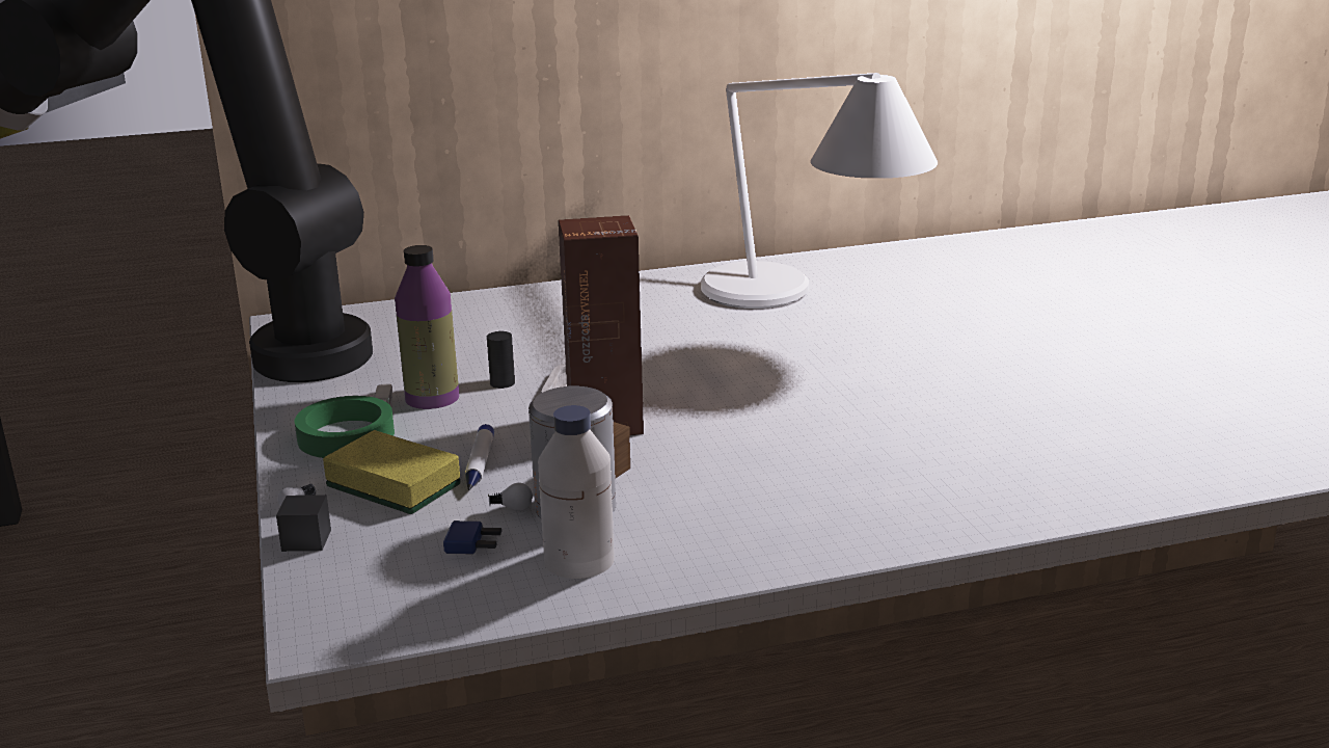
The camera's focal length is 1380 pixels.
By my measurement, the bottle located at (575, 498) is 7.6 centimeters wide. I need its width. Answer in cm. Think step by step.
Physical size ≈ 7.6 cm (as stated)
So the width is 7.6 cm.
